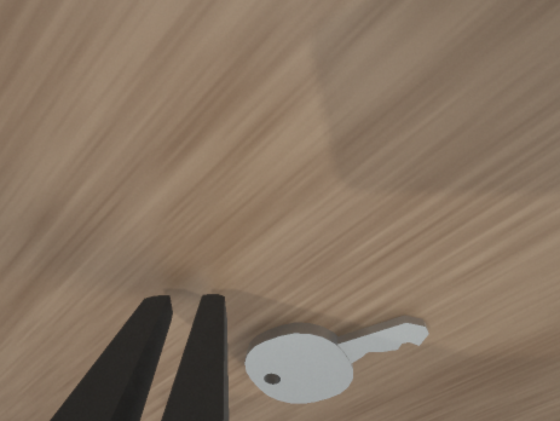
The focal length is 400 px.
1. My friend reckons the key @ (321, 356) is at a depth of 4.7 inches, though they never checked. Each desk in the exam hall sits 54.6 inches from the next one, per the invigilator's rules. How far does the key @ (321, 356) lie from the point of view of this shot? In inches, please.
3.5 inches
